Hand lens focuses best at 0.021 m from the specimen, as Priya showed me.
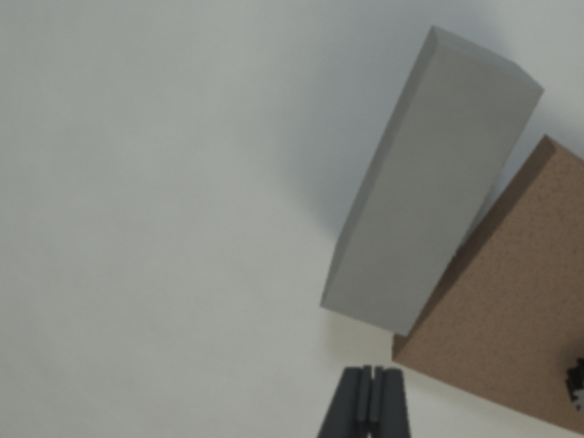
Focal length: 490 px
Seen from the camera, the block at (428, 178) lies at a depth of 0.22 m.
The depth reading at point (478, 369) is 0.32 m.
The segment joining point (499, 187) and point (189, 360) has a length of 0.3 m.
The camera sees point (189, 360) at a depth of 0.42 m.
